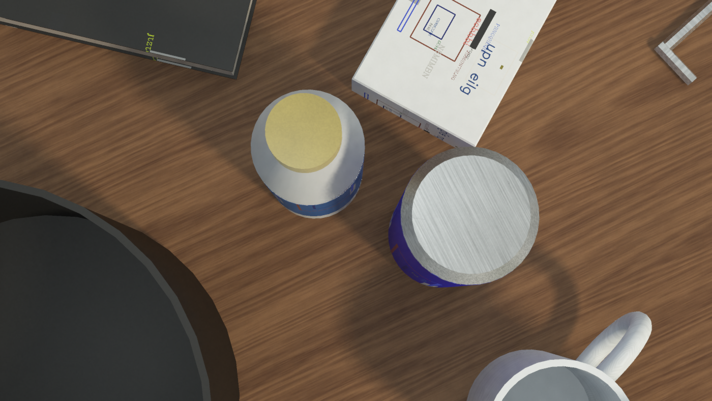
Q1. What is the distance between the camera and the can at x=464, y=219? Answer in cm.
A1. ~36.7 centimeters

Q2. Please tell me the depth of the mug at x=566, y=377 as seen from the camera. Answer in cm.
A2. ~49 centimeters

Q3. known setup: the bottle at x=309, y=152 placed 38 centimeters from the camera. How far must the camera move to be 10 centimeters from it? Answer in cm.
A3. 28 centimeters

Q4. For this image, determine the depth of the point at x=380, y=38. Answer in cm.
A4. ~48.3 centimeters

